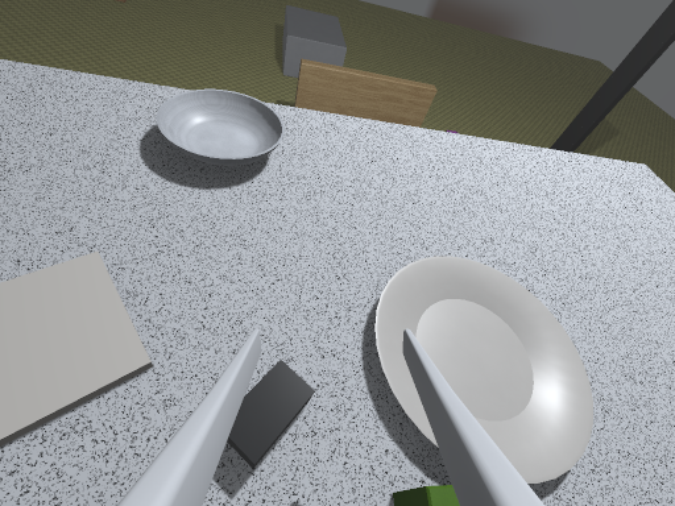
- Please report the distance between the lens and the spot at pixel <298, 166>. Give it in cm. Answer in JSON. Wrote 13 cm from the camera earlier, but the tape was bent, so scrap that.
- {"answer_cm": 40.3}
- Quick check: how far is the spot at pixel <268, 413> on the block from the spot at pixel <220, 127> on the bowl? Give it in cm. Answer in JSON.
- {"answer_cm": 33.6}
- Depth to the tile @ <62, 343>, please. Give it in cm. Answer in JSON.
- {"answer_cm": 22.1}
